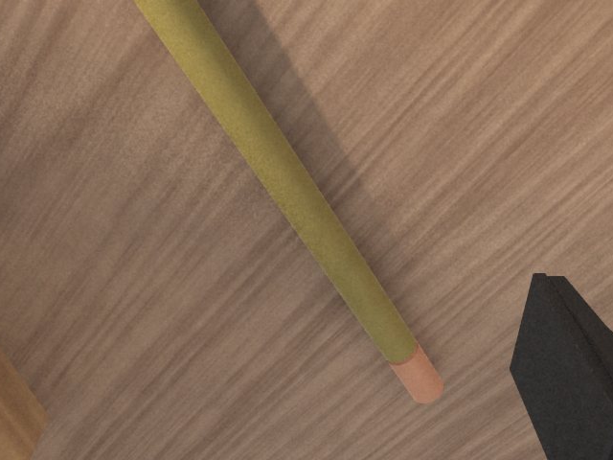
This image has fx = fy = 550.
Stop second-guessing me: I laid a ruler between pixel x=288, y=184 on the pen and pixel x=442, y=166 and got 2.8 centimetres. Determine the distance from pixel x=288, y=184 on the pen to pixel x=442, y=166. 2.8 centimetres
